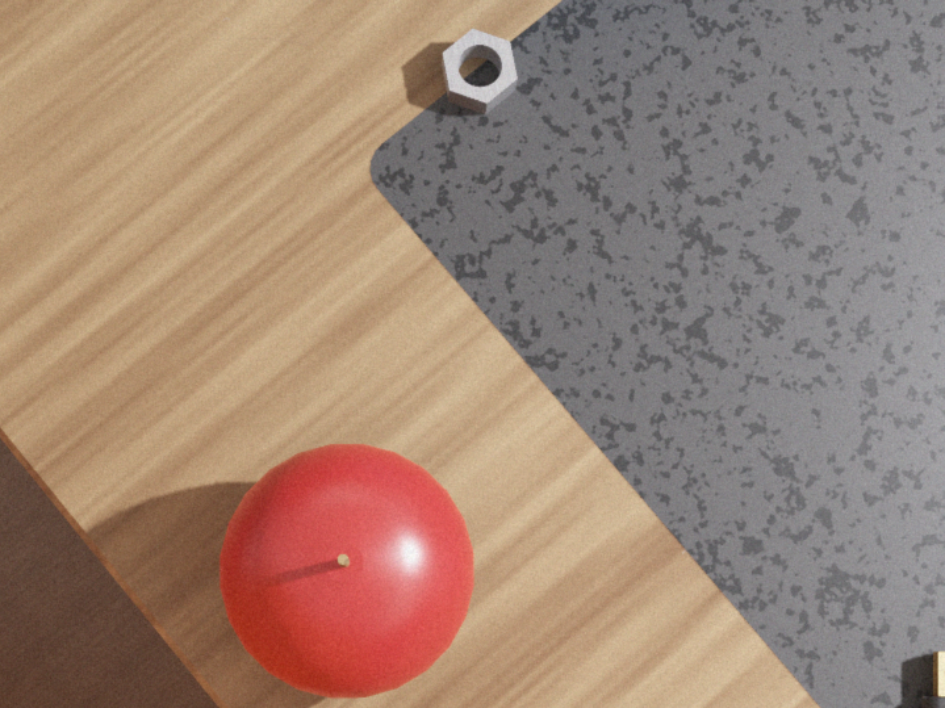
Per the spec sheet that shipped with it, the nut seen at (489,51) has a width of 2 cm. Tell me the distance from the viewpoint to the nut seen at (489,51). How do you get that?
Real size = 2.0 cm, as given
Edges: (441, 58), (516, 84)
Size in pixels = √((516 − 441)² + (84 − 58)²) = 79 px
Focal length ≈ 1780 px
Distance = focal length × real size / size in pixels = 1780 × 2.0 / 79 = 45.1 cm
